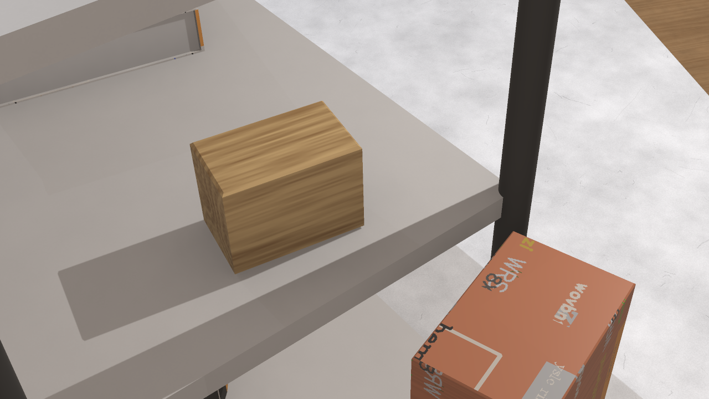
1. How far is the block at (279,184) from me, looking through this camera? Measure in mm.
The block at (279,184) is at a depth of 399 mm.
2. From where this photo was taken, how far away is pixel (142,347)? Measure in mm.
The z-distance from the camera to pixel (142,347) is 392 mm.
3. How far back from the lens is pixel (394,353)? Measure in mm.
Measured from the camera, pixel (394,353) is 609 mm away.
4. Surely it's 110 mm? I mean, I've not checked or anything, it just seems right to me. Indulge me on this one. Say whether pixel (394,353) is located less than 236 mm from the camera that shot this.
no
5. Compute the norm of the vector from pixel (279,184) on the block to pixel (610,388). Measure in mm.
Measured in 3D, the distance from pixel (279,184) on the block to pixel (610,388) is 312 mm.
